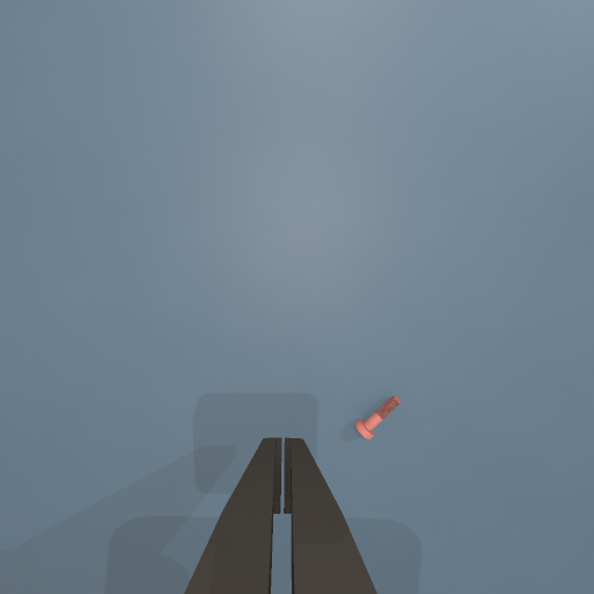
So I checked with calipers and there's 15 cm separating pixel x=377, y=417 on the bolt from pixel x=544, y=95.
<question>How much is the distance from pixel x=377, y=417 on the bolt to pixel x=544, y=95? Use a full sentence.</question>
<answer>The distance from pixel x=377, y=417 on the bolt to pixel x=544, y=95 is 15 cm.</answer>
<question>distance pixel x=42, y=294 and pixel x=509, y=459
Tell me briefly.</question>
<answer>The Euclidean distance from pixel x=42, y=294 to pixel x=509, y=459 measures 23.6 cm.</answer>
